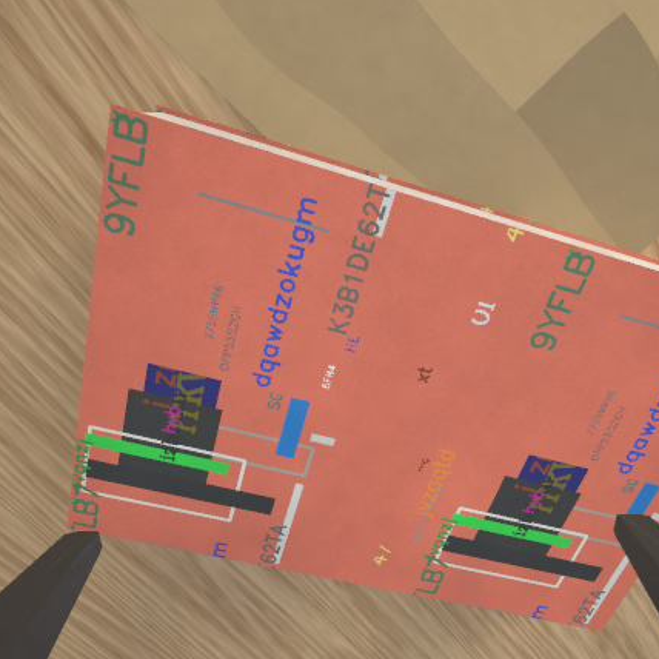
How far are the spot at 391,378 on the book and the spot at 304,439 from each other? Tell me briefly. The distance is about 3.4 cm.
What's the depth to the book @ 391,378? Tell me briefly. Depth: 15 cm.
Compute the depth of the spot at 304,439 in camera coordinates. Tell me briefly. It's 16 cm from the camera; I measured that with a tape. 16 cm.
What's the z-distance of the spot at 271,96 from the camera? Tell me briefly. 15.1 cm from the camera.
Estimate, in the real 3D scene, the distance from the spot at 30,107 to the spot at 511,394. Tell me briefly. 16.5 cm
